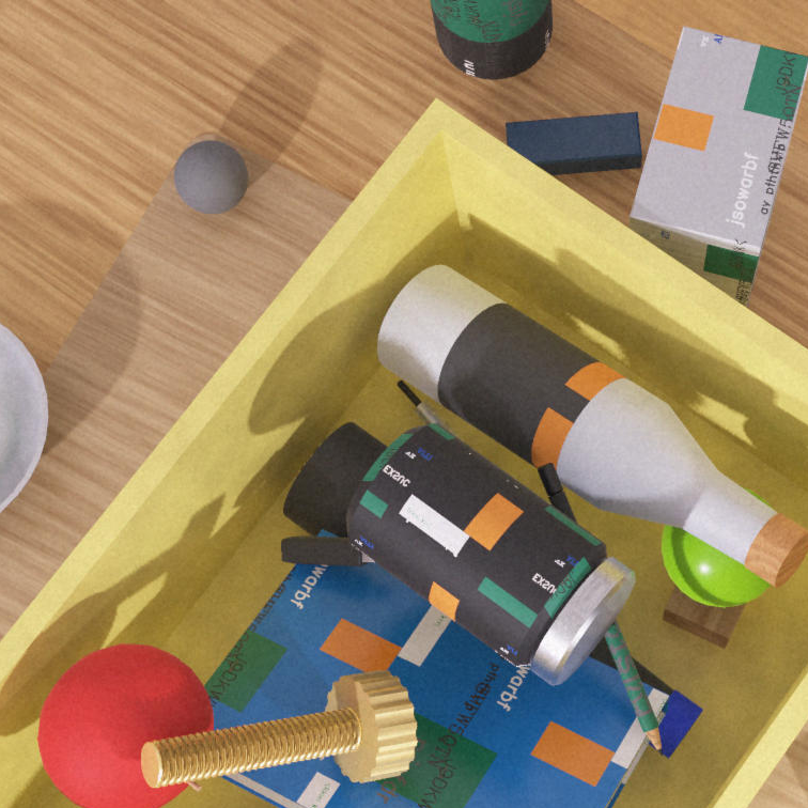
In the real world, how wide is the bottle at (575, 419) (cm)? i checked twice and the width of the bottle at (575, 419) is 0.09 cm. 0.09 cm can't be right. It looks like about 5.9 cm.
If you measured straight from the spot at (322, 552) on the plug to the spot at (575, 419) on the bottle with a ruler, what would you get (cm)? About 14.1 cm.
